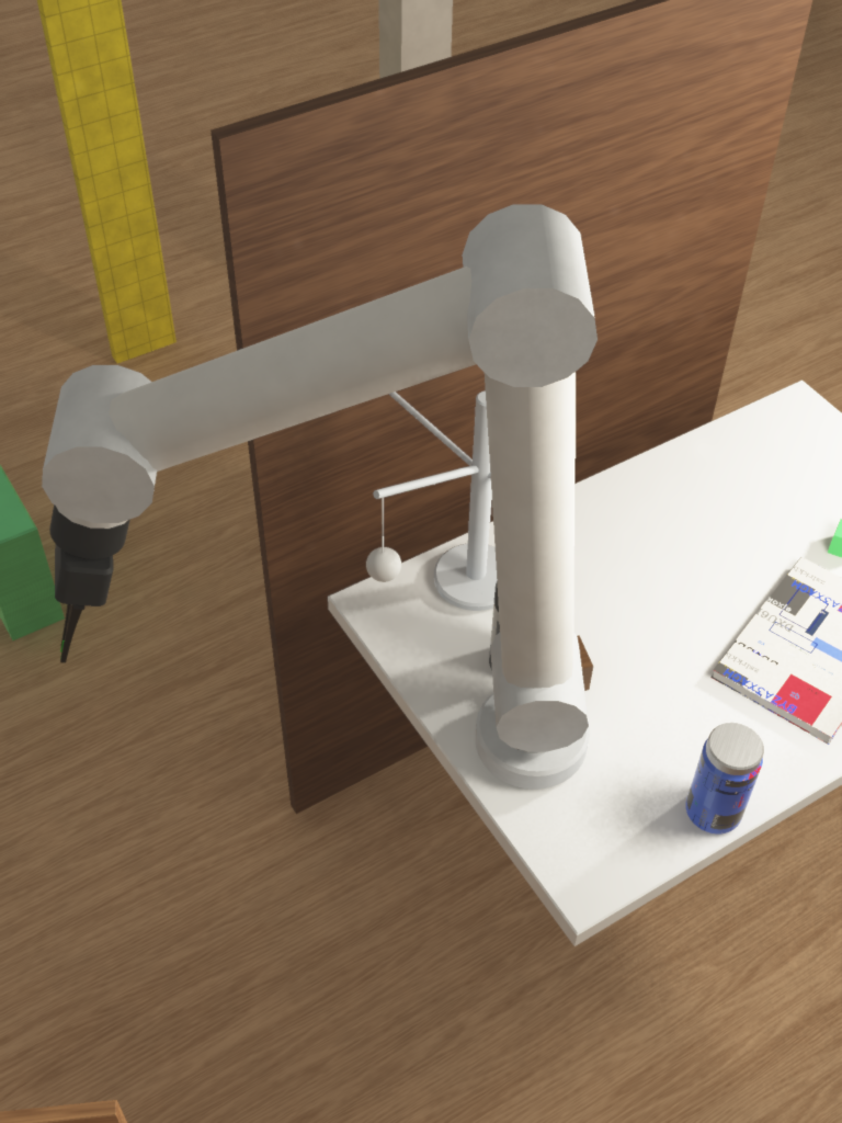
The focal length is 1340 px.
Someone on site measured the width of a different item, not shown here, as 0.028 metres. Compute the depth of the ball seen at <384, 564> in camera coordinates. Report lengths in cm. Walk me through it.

True size ≈ 3.8 cm
Edge pixels: (366, 564), (400, 564)
Size in pixels = 400 − 366 = 34 px
Distance = focal length × true size ÷ size in pixels = 1340 × 3.8 ÷ 34 = 149.8 cm
